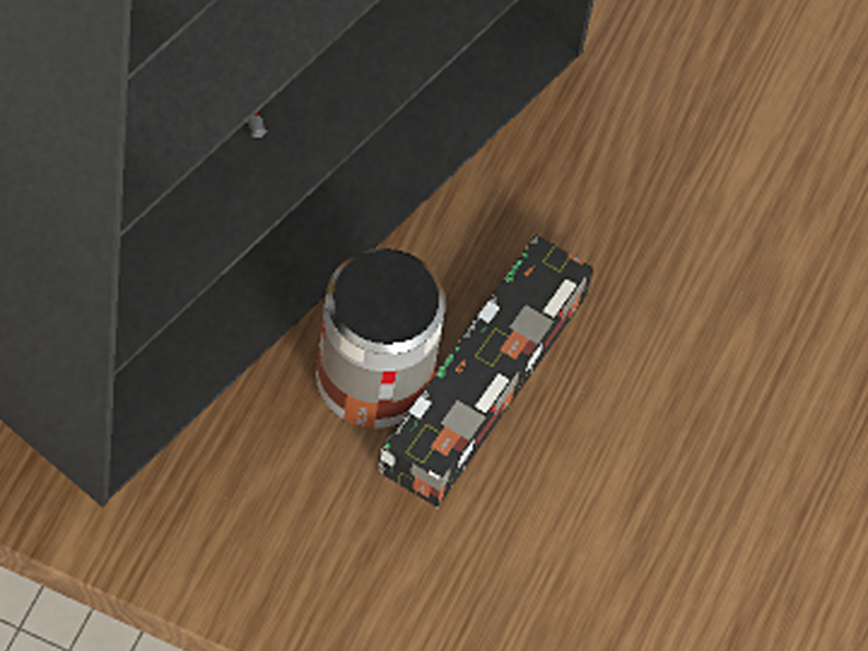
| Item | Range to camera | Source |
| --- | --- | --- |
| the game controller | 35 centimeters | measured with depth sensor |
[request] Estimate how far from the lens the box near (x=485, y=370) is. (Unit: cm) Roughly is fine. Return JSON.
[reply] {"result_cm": 286}
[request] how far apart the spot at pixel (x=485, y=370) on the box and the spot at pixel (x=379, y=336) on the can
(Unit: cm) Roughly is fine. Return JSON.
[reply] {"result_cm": 10}
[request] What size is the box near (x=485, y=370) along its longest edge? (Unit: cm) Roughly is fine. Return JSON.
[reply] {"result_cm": 19}
